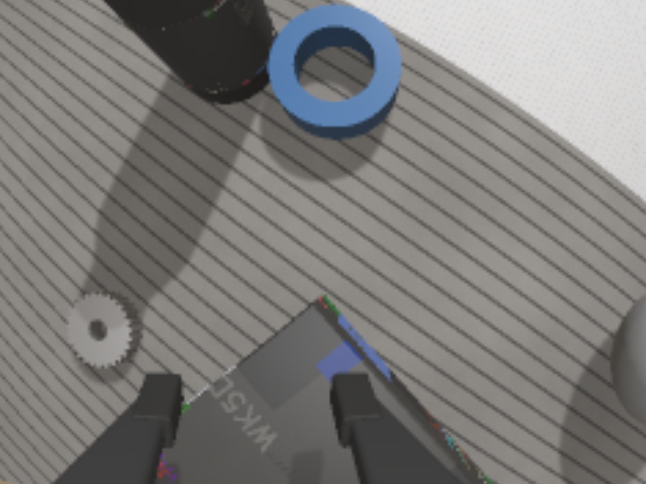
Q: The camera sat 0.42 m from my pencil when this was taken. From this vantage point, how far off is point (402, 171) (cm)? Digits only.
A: 19.3
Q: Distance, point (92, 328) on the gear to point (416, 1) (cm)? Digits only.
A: 85.7
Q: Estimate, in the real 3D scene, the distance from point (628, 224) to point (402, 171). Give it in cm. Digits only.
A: 10.3
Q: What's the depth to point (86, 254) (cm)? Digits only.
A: 20.3
